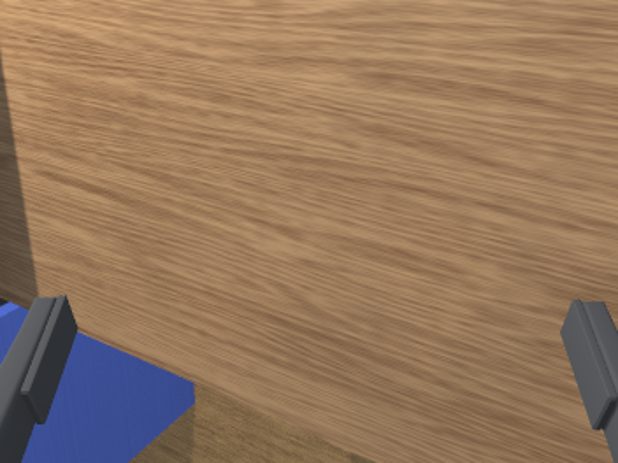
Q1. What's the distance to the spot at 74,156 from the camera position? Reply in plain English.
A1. 24 inches from the camera.

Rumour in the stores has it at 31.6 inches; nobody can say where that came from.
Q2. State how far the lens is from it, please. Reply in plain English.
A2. 24 inches from the camera.

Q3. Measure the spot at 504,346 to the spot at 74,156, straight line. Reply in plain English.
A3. Roughly 16 inches in a straight line.

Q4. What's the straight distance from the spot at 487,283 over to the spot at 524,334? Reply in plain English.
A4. Around 1.6 inches, point to point.

